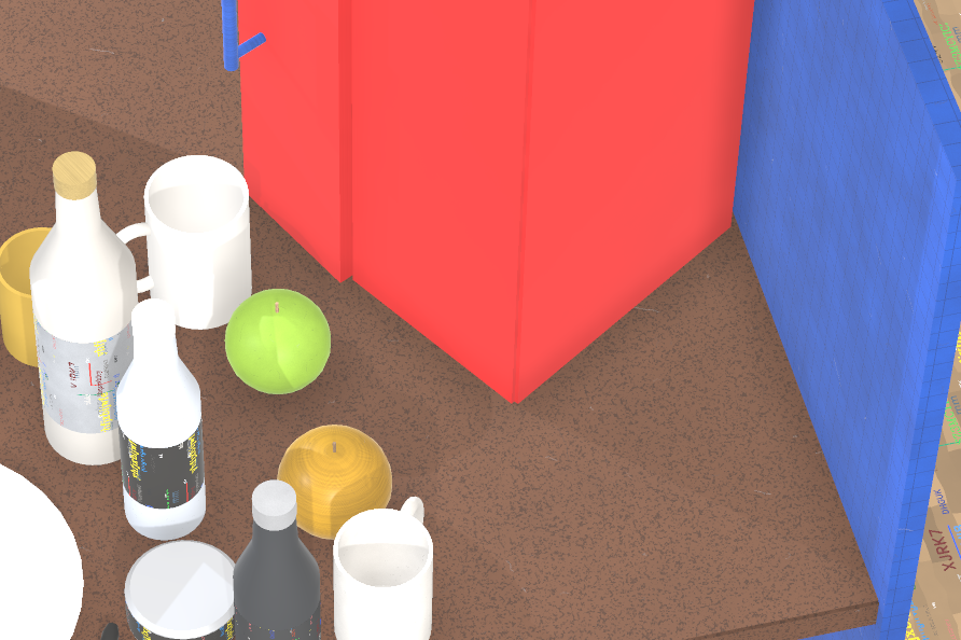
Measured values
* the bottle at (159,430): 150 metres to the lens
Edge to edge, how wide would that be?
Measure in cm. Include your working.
150 metres can't be right, so I'll go by the picture.
Depth ≈ 308.3 cm
Endpoints: (117, 422), (200, 416)
Size in the image = √((200 - 117)² + (422 - 416)²) = 83 px
Focal length ≈ 4340 px
Actual size = depth × size in the image / focal length = 308.3 × 83 / 4340 = 5.9 cm
